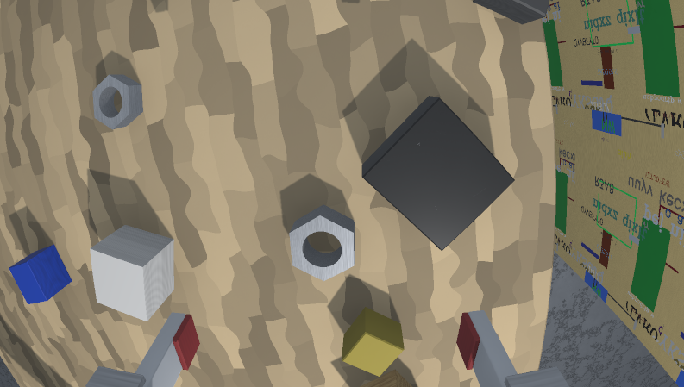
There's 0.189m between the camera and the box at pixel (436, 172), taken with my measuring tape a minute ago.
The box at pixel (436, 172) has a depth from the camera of 0.189m.
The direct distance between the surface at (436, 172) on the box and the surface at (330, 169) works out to 0.068m.
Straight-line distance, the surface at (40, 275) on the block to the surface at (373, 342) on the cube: 0.281m.
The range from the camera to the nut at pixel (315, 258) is 0.231m.
